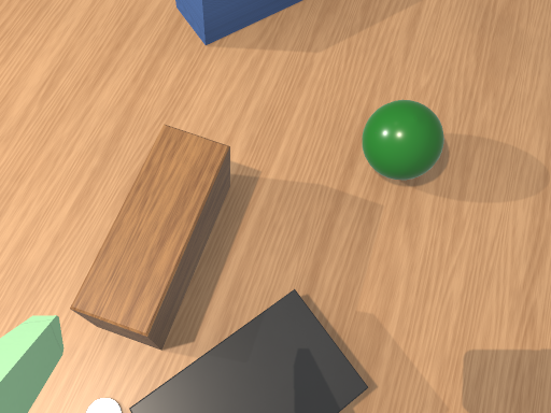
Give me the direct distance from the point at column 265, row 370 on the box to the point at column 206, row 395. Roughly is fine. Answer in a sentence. They're about 4 cm apart.
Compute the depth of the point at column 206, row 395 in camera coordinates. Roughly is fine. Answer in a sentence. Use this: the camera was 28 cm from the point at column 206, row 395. You said it's 28 cm.
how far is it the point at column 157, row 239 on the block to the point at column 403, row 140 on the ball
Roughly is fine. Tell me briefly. Straight line: 17 cm.
